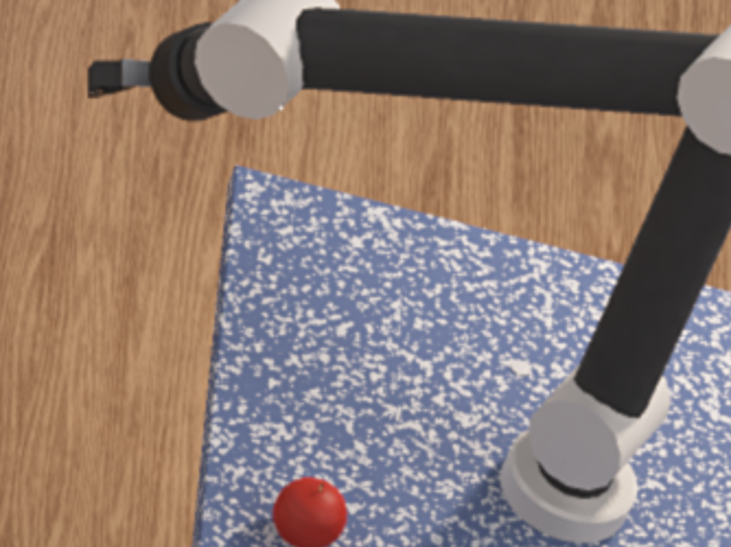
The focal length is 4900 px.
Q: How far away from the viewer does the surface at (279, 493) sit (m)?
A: approximately 4.36 m
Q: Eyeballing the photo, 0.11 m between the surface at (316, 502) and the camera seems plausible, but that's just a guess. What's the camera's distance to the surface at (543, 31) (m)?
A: approximately 4.21 m
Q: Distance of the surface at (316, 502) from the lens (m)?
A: approximately 4.33 m
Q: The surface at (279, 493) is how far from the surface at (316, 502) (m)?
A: approximately 0.04 m
